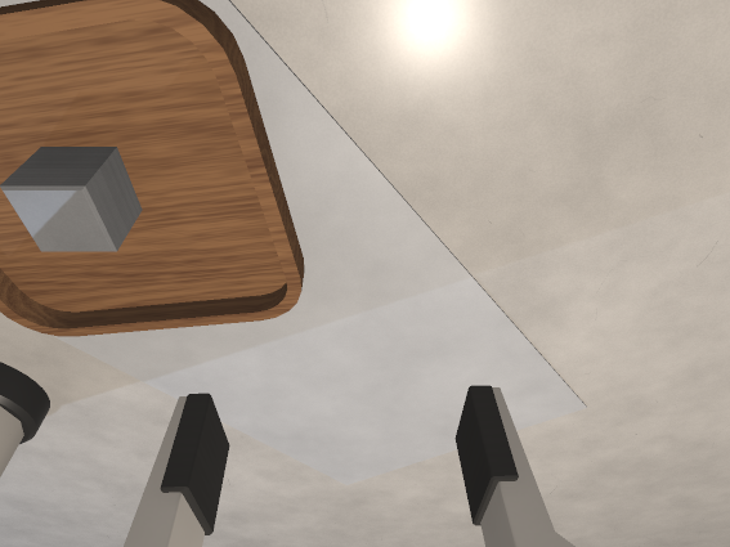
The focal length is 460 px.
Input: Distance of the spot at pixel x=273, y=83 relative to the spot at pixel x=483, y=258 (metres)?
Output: 0.124 metres
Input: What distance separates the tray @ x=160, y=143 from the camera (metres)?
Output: 0.176 metres
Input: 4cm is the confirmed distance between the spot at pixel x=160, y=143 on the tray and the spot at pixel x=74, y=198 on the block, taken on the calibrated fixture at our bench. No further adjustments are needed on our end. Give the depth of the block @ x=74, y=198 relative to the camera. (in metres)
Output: 0.168 metres
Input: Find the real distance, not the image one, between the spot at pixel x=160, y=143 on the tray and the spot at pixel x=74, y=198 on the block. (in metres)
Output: 0.04 metres
